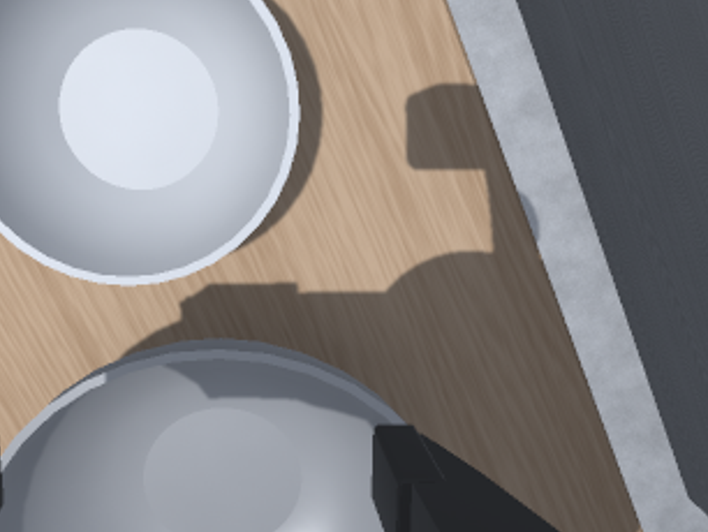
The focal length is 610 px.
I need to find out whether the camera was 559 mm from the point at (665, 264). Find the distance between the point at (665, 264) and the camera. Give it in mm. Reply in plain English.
Along the camera's viewing axis, the point at (665, 264) is 948 mm out.
